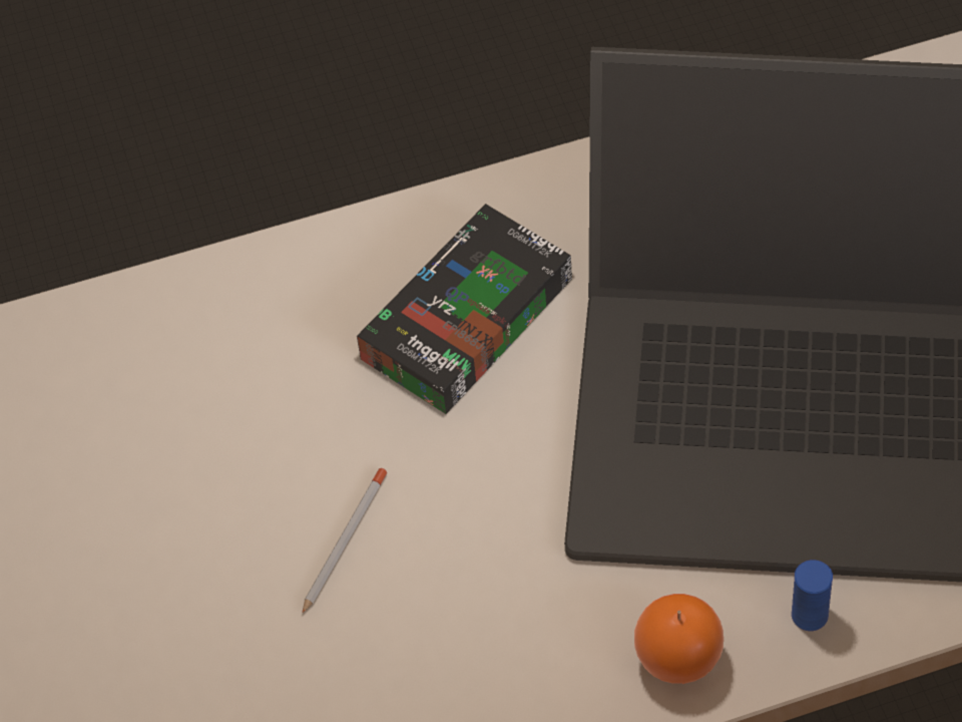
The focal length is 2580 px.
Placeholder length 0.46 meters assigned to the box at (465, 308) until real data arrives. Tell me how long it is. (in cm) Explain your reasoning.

Depth ≈ 203.1 cm
Edges: (395, 381), (534, 233)
Size in pixels = √((534 - 395)² + (381 - 233)²) = 203 px
Physical size = depth · size in pixels / focal length = 203.1 · 203 / 2580 = 16.0 cm
